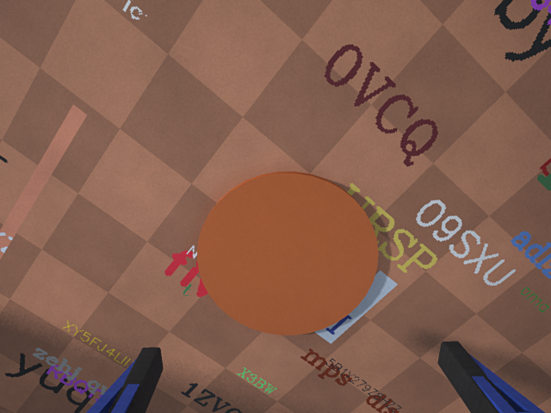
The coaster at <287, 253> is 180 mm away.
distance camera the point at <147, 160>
170 mm
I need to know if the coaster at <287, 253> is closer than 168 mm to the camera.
no
